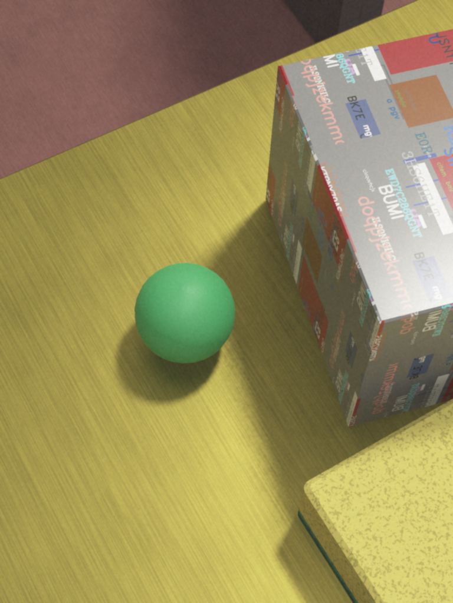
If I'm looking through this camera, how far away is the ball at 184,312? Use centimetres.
42.7 centimetres, roughly.
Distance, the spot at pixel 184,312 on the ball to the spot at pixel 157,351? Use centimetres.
About 2.3 centimetres apart.
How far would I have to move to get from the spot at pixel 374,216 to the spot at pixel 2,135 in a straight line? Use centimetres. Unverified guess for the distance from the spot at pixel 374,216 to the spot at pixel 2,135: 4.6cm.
Around 122.5 centimetres, point to point.
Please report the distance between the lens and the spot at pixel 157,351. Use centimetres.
Approximately 43.9 centimetres.
